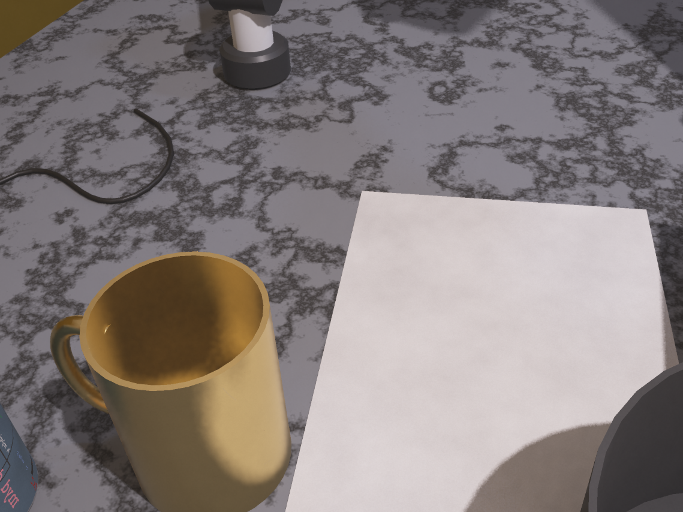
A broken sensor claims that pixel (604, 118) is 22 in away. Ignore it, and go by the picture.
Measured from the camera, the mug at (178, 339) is 16.5 in away.
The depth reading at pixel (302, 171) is 24.6 in.
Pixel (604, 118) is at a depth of 26.2 in.
